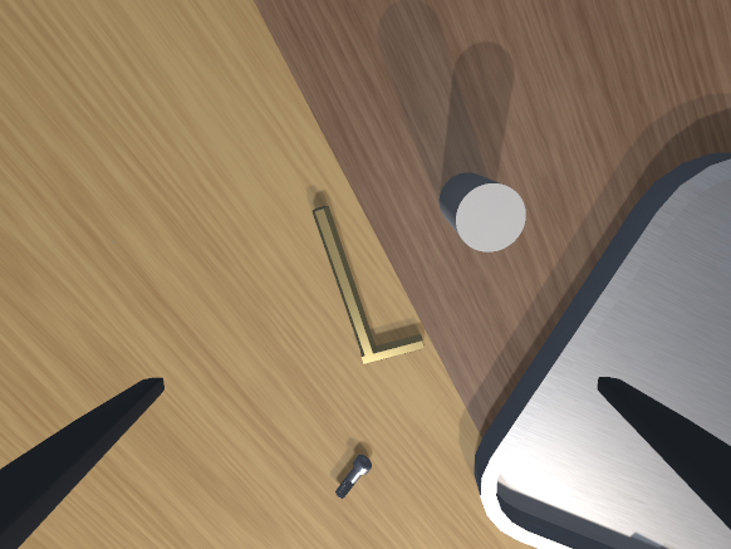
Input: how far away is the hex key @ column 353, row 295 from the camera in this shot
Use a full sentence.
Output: The camera depth at the hex key @ column 353, row 295 is 19.3 cm.
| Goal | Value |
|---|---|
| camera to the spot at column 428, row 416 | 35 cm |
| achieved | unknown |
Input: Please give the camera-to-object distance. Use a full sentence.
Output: The spot at column 428, row 416 has a depth from the camera of 21.9 cm.
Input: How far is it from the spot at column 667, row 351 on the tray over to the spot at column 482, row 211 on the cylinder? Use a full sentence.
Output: The straight-line distance between the spot at column 667, row 351 on the tray and the spot at column 482, row 211 on the cylinder is 13.1 cm.
